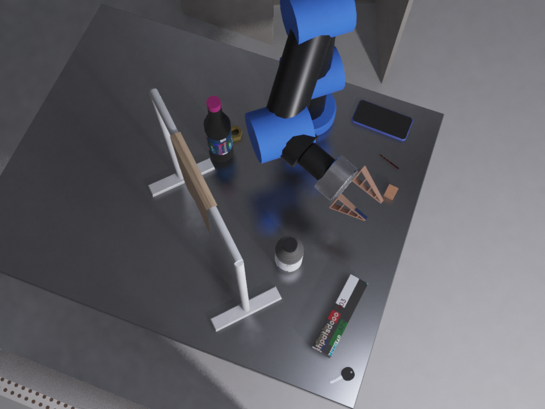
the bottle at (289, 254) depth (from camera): 1.26 m
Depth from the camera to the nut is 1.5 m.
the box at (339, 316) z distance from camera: 1.31 m
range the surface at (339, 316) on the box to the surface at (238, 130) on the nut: 0.53 m
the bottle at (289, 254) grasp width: 0.06 m
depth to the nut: 1.5 m
